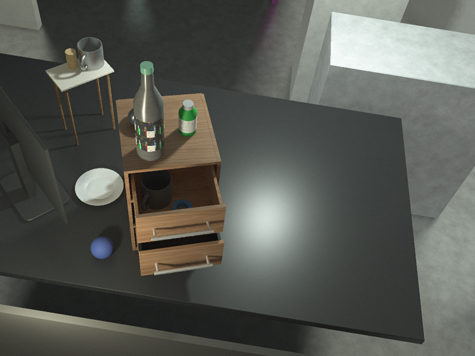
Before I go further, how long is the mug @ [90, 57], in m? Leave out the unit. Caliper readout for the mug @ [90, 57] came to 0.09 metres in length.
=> 0.09
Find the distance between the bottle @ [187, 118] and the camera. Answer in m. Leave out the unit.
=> 1.12
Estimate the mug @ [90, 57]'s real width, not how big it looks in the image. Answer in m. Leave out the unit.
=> 0.06
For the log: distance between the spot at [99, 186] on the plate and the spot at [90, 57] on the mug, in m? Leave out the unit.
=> 0.35
